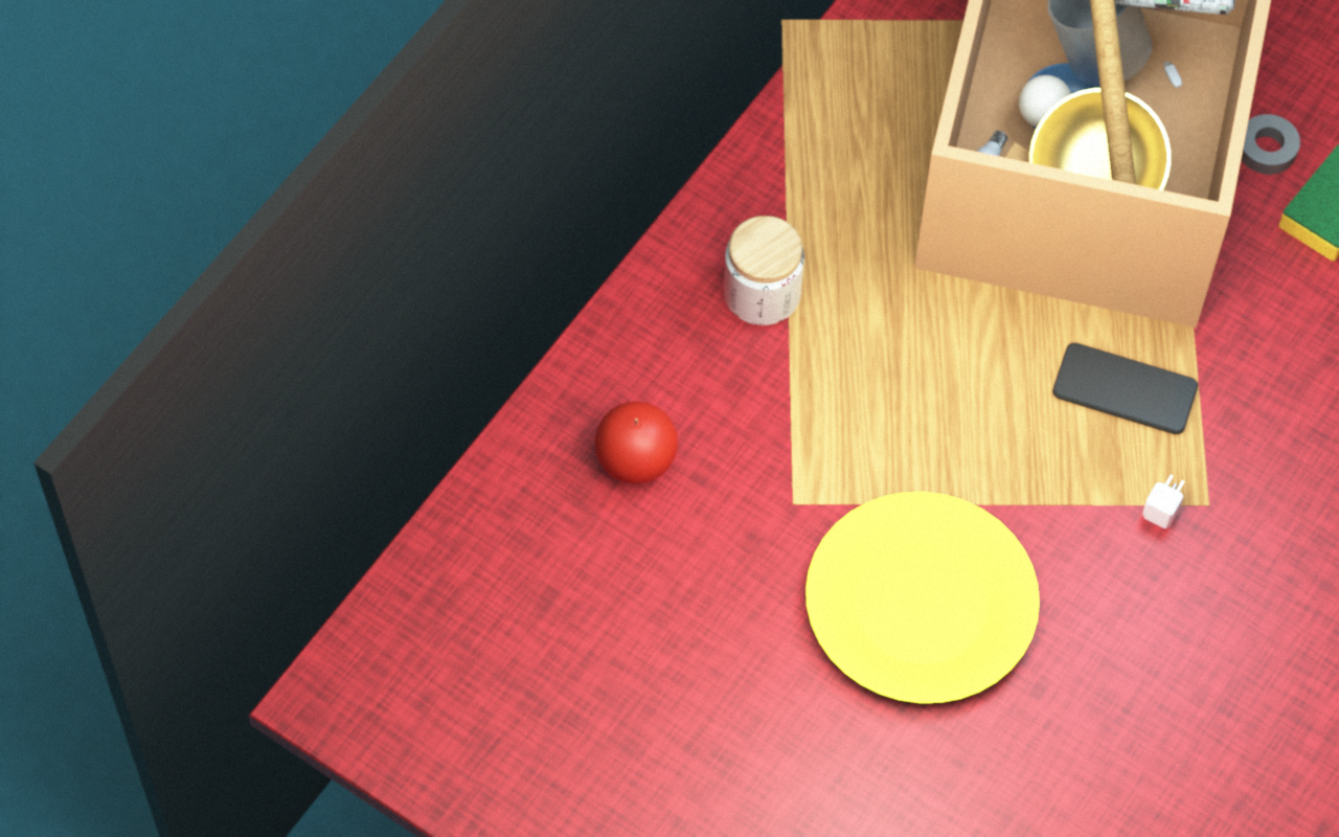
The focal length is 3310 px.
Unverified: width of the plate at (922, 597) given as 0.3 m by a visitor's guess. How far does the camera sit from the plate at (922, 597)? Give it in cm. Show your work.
True span ≈ 22.9 cm
Endpoints: (807, 597), (1038, 597)
Apparent span = 1038 − 807 = 231 px
Distance from the camera = focal length × true span / apparent span = 3310 × 22.9 / 231 = 328.1 cm
